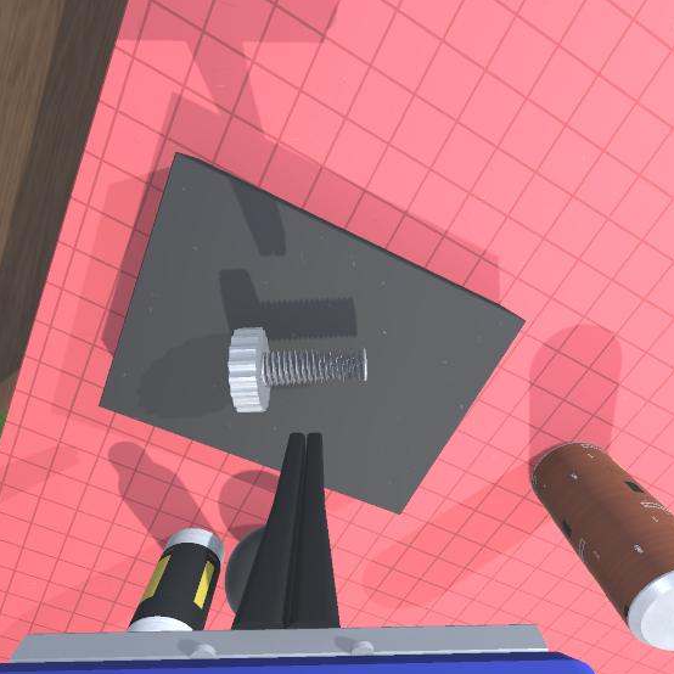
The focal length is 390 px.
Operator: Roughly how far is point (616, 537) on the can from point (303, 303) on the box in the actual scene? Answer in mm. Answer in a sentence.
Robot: The straight-line distance between point (616, 537) on the can and point (303, 303) on the box is 242 mm.
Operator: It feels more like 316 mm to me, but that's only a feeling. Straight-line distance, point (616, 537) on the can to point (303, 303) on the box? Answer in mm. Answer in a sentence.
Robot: As the crow flies, point (616, 537) on the can to point (303, 303) on the box is 242 mm.
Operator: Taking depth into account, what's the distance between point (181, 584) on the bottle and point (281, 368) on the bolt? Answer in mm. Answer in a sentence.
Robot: The 3D distance between point (181, 584) on the bottle and point (281, 368) on the bolt comes to 204 mm.
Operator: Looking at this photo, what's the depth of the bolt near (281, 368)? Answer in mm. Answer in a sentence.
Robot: The z-distance from the camera to the bolt near (281, 368) is 219 mm.
